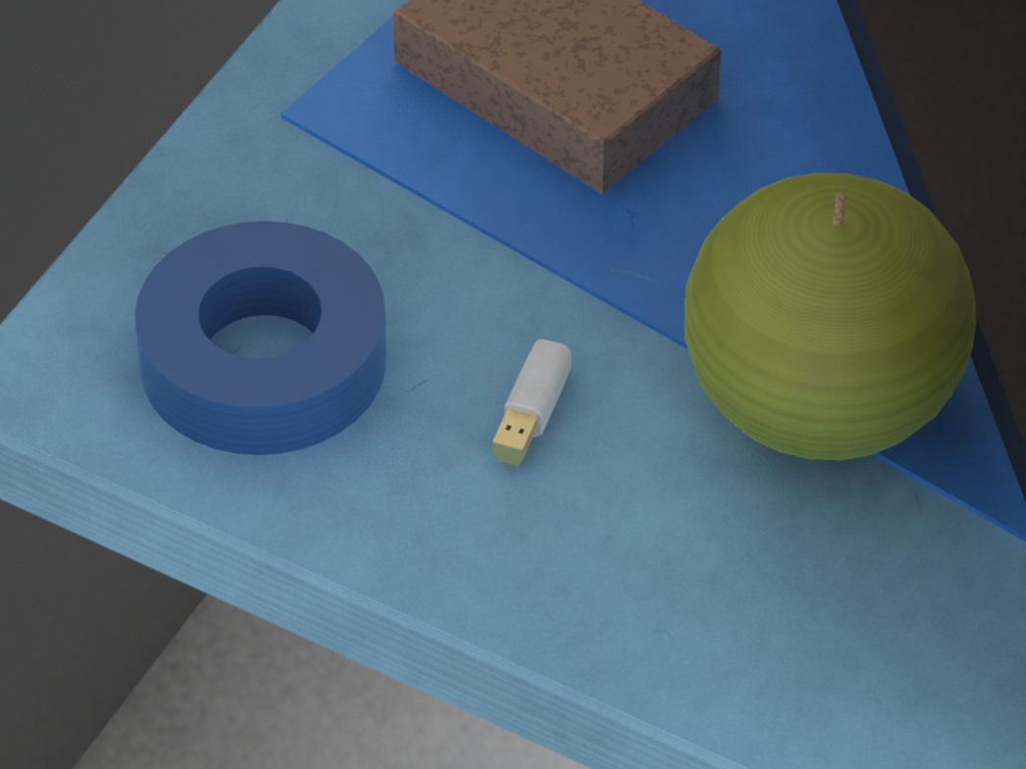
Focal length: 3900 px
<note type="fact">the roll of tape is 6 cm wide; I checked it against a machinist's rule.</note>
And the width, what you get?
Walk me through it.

Real size = 6.0 cm (from the question)
There's nothing to calculate: the width is 6.0 cm.
